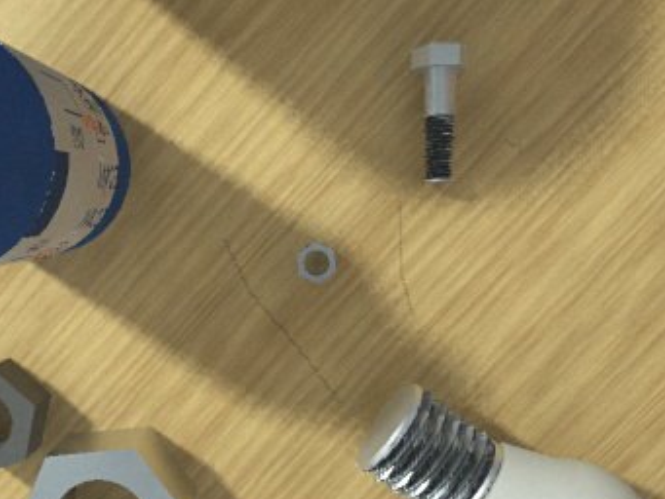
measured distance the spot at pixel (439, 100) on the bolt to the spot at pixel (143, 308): 4 in
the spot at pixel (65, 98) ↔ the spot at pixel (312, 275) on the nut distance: 3 in
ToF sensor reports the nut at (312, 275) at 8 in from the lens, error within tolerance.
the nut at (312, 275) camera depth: 8 in
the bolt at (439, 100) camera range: 8 in
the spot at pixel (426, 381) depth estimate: 8 in
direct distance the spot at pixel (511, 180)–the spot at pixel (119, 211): 4 in
